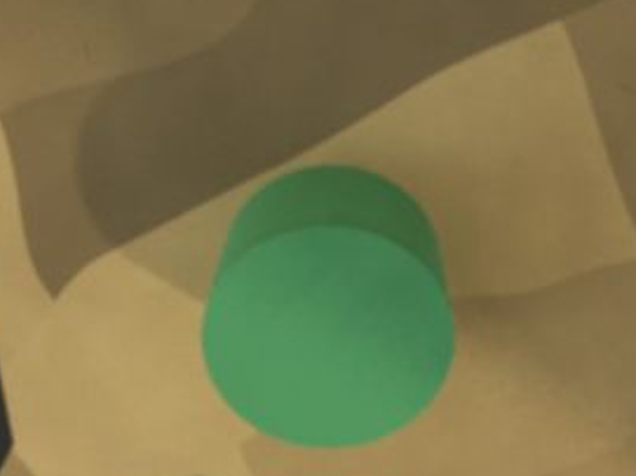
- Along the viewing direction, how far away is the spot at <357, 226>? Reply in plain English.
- Somewhere near 16.8 centimetres.
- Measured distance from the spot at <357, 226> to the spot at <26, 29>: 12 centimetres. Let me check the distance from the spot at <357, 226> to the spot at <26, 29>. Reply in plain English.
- Straight line: 12 centimetres.
